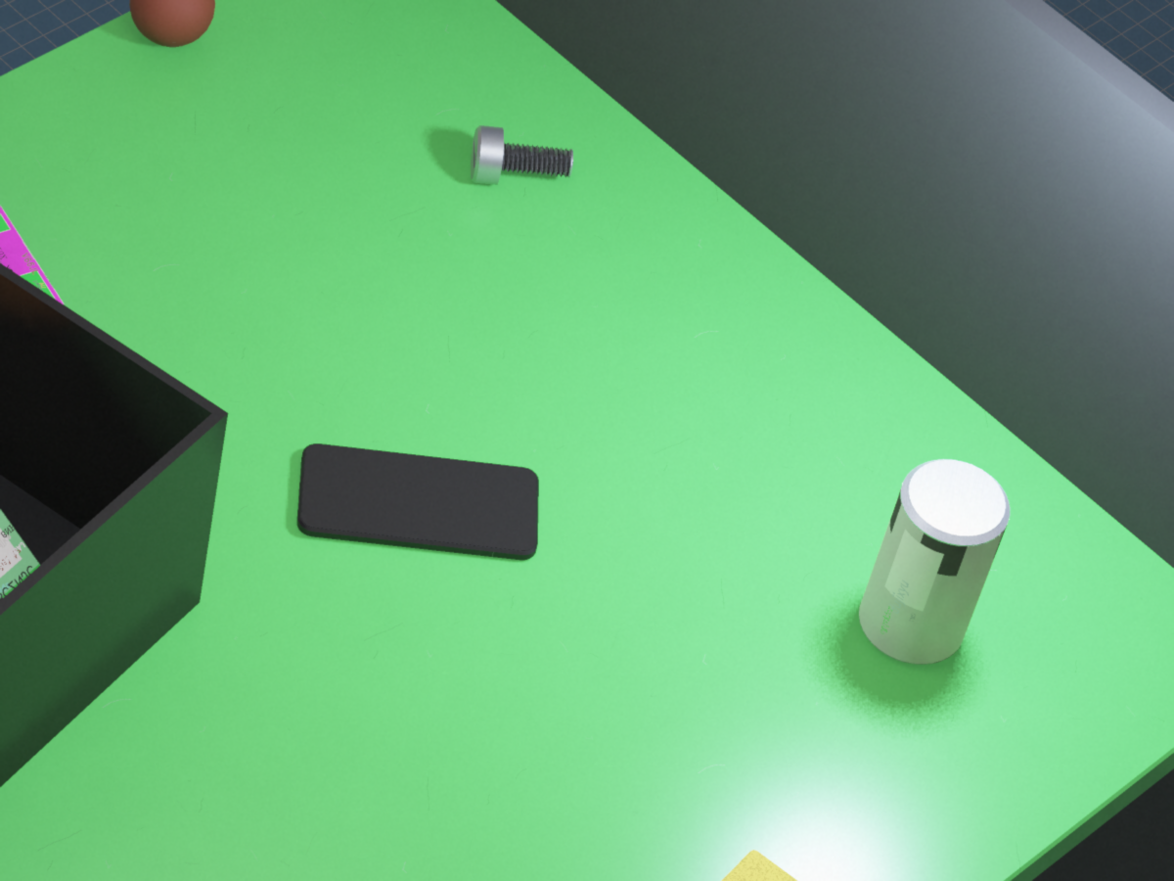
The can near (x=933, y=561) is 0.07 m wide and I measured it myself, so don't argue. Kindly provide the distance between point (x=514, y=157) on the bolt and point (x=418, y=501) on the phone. About 0.32 m.
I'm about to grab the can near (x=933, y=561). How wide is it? 0.07 m.
